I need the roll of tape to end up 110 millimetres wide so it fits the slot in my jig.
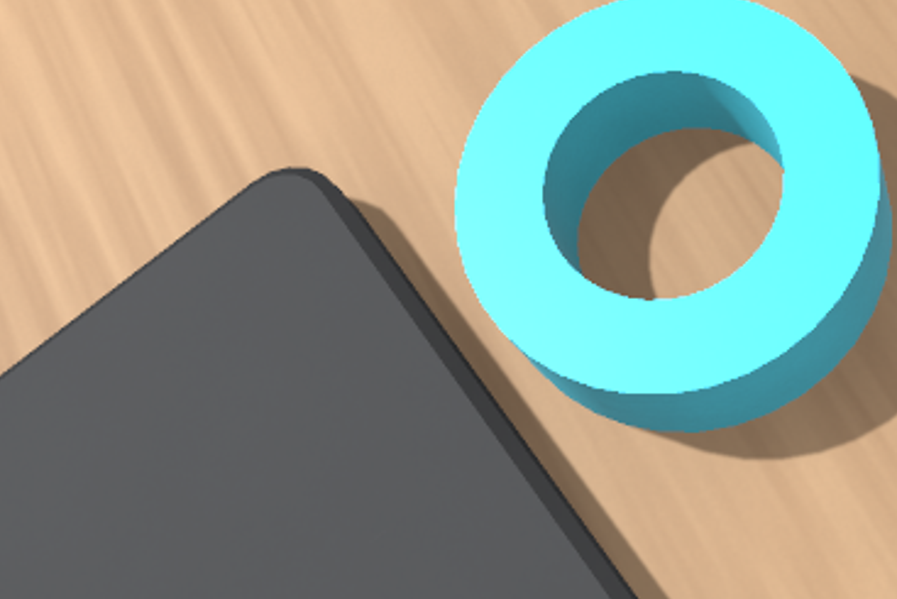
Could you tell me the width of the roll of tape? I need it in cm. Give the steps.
Depth: about 22.9 cm
Opposite edges: (526, 53), (835, 362)
Span in the image = sqrt((835 - 526)^2 + (362 - 53)^2) = 437 px
Focal length: about 1730 px
Real span = depth * span in the image / focal length = 22.9 * 437 / 1730 = 5.8 cm
